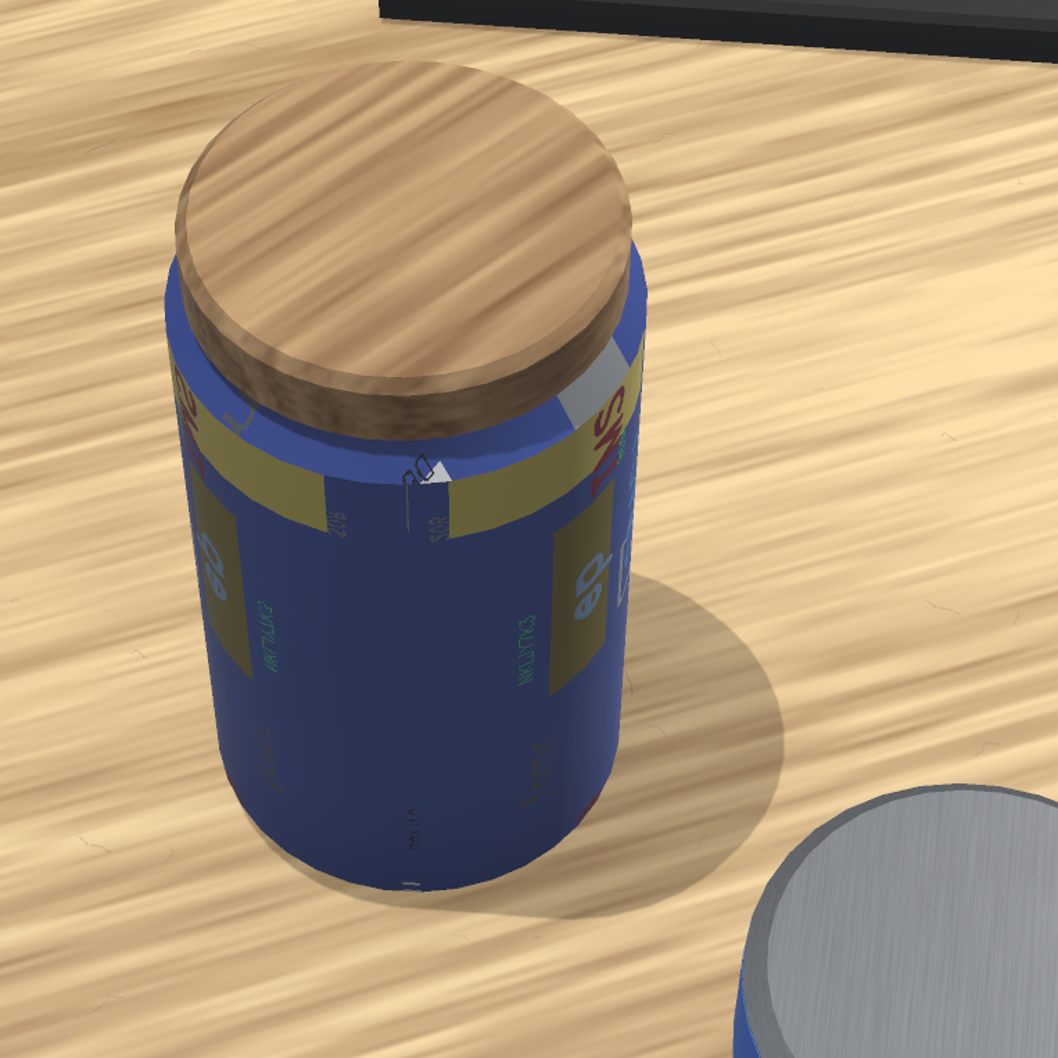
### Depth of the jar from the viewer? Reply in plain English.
Estimated at 467 millimeters.

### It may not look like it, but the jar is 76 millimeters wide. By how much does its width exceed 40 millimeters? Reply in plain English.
It works out to 36 millimeters.

